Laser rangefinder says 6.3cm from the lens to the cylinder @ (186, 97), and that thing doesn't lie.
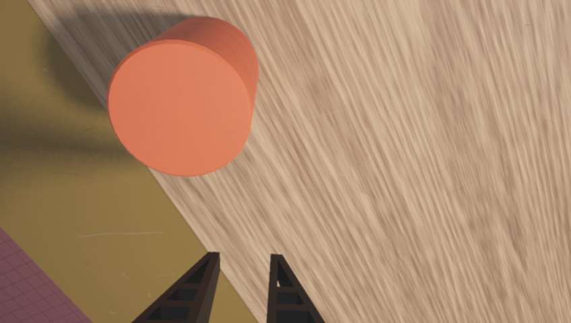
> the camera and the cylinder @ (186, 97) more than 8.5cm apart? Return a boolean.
False
